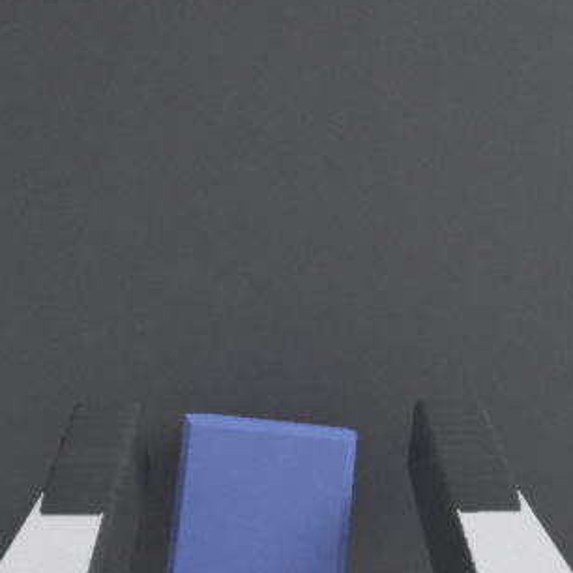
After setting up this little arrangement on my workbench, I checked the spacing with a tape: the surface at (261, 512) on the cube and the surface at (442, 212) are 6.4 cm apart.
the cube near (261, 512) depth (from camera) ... 9.7 cm
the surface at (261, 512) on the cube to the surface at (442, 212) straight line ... 6.4 cm
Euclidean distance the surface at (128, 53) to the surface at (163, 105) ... 1.3 cm
